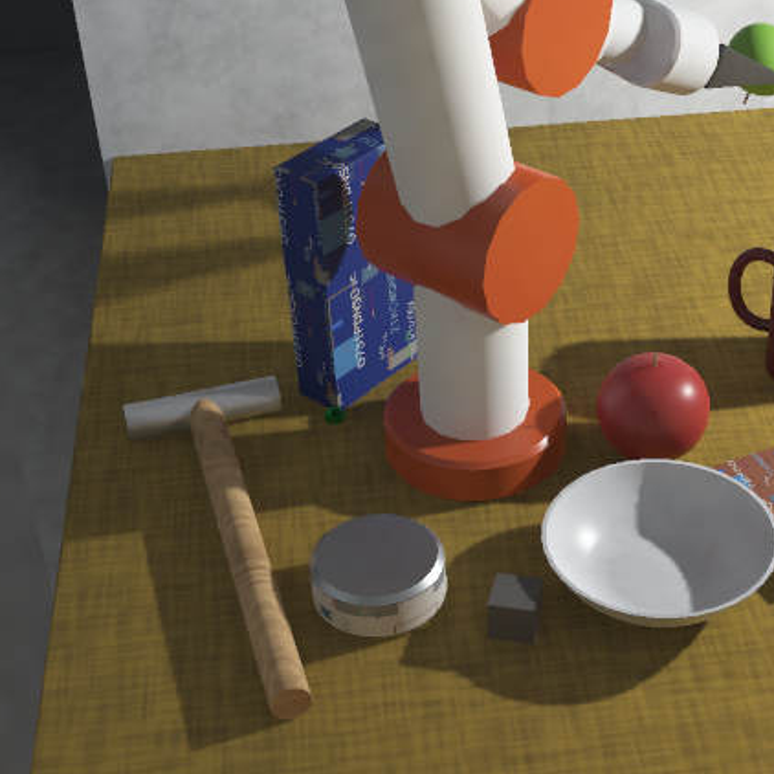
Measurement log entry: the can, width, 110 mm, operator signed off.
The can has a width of 110 mm.
